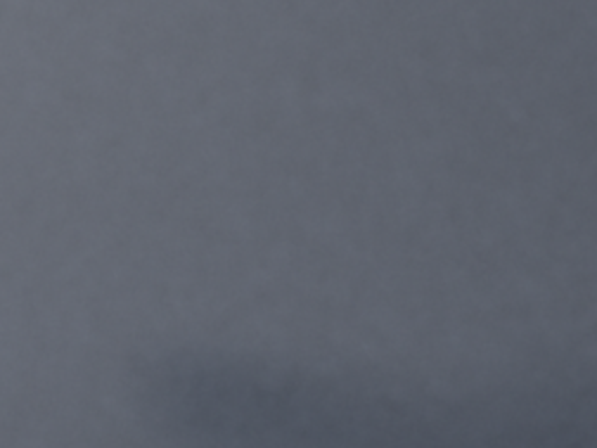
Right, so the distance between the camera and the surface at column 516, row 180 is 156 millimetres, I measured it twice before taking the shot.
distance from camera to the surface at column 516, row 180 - 156 millimetres.
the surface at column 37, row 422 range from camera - 177 millimetres.
